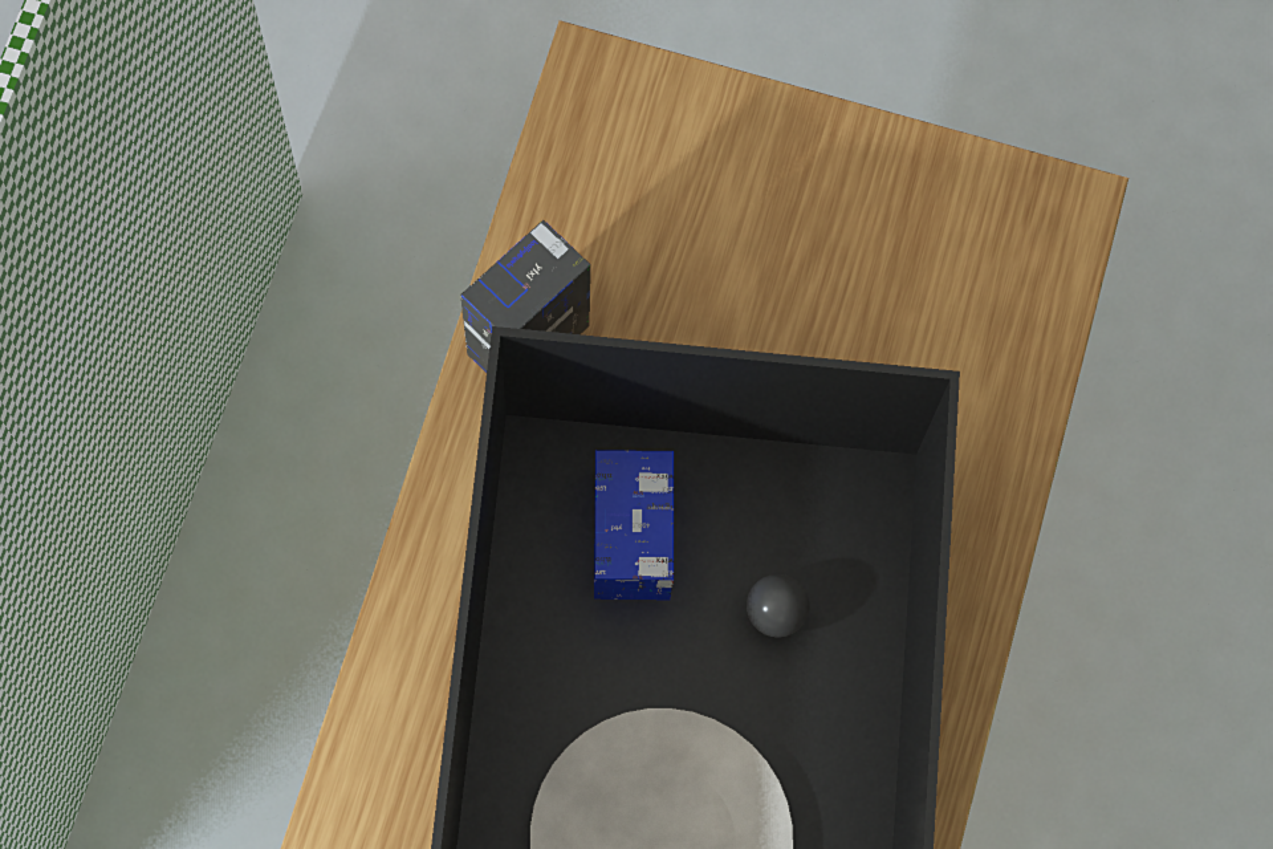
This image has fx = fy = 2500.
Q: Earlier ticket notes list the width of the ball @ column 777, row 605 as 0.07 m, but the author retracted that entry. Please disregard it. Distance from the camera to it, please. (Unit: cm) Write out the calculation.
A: True size ≈ 5.5 cm
Edge pixels: (751, 619), (806, 591)
Apparent size = √((806 - 751)² + (619 - 591)²) = 62 px
Distance from the camera = focal length × true size / apparent size = 2500 × 5.5 / 62 = 221.8 cm
